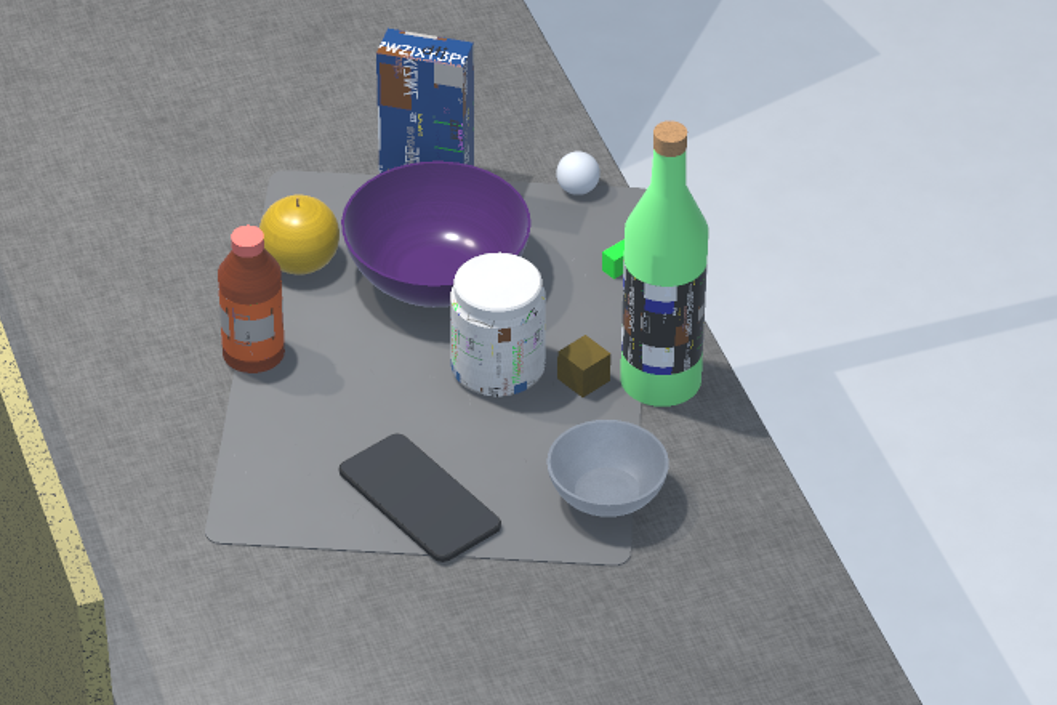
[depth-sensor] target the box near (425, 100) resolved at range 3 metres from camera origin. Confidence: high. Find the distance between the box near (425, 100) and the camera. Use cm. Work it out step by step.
Depth: about 300.0 cm, as given
So the depth is 300.0 cm.
